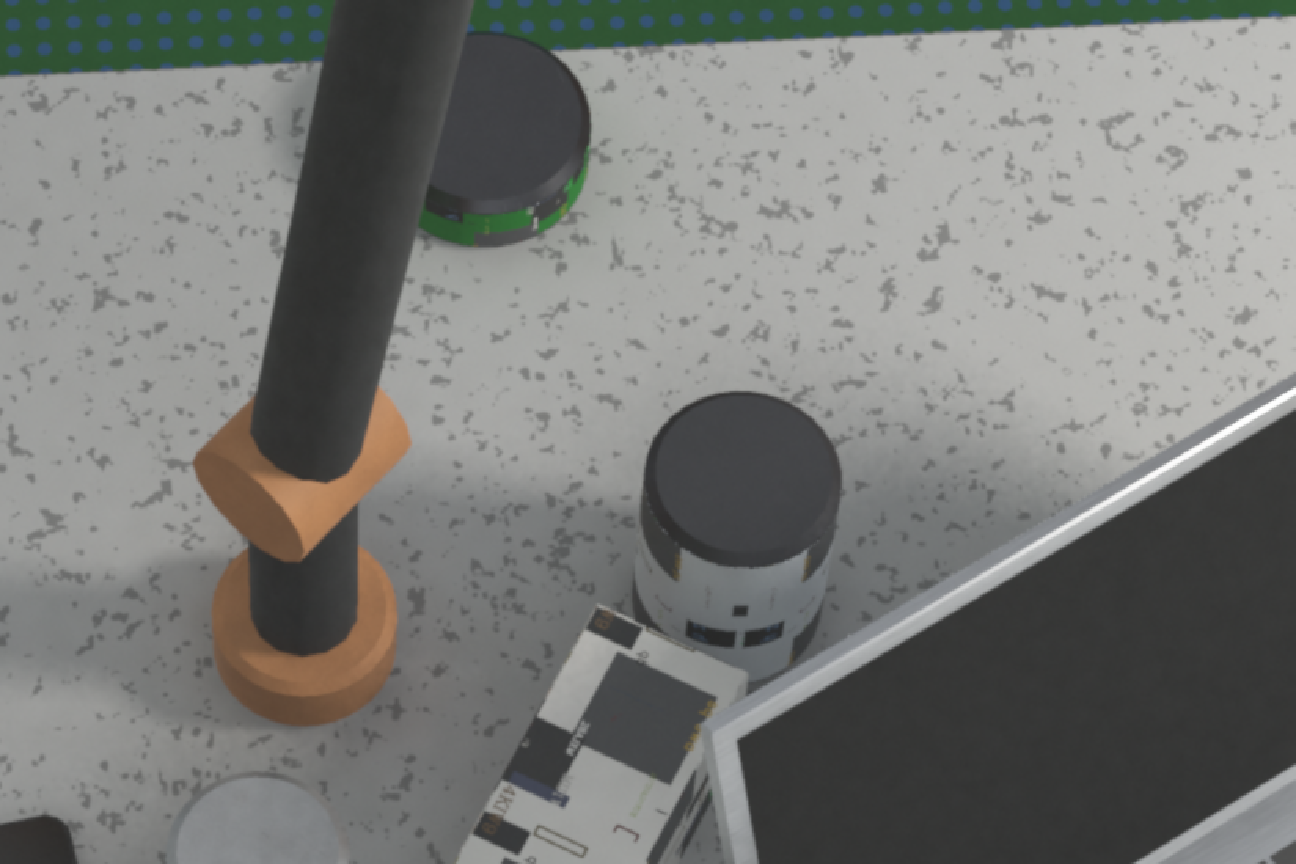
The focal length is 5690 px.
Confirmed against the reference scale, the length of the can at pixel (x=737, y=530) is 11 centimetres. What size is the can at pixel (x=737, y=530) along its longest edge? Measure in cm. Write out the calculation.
Real span = 11.0 cm (from the question)
There's nothing to calculate: the length is 11.0 cm.
